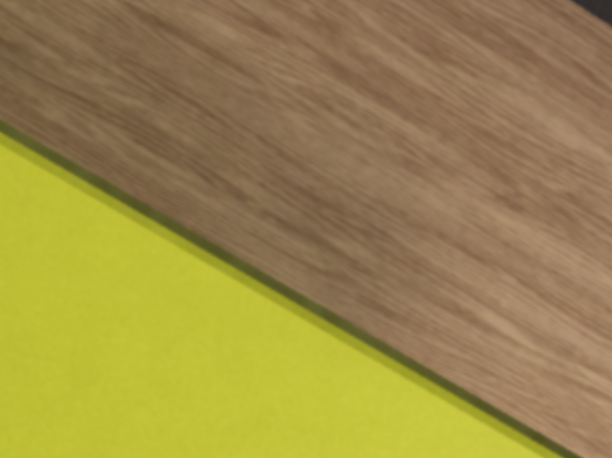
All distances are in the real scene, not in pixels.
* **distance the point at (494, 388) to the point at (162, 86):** 546 millimetres
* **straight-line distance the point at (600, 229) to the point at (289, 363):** 1054 millimetres
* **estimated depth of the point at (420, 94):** 1152 millimetres
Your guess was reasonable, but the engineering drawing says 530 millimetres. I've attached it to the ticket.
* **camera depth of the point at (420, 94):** 530 millimetres
